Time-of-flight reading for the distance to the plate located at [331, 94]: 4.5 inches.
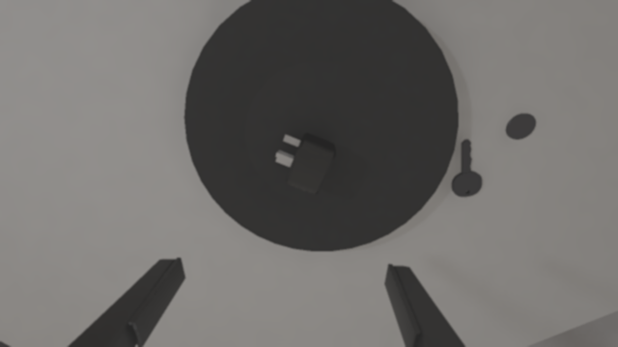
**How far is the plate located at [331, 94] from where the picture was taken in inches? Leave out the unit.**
4.5

